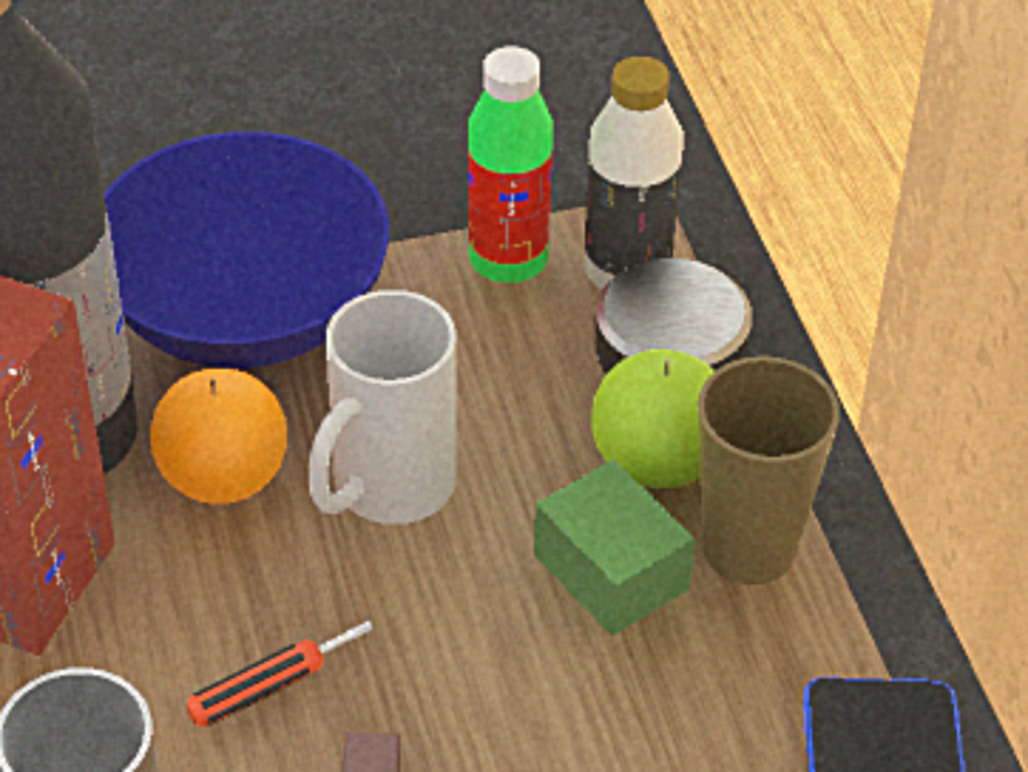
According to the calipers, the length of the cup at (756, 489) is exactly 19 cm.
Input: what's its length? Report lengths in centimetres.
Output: 19 cm.
